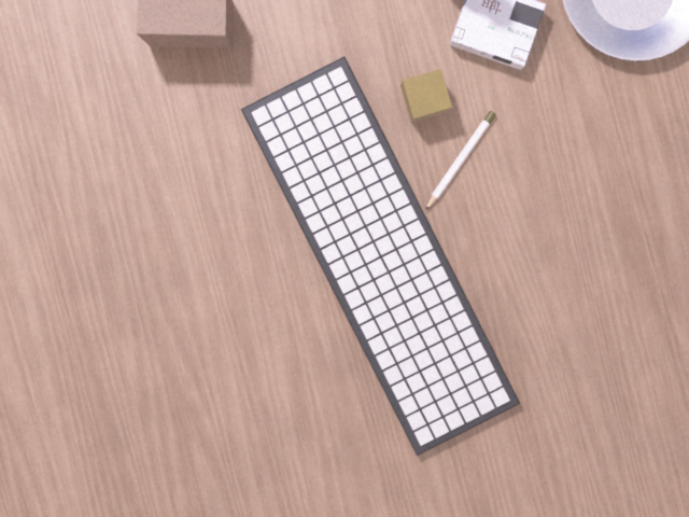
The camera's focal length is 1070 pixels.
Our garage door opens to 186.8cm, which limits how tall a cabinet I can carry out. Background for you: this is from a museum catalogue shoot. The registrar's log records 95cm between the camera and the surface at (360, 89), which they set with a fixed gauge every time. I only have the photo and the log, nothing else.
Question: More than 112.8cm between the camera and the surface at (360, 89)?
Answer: No

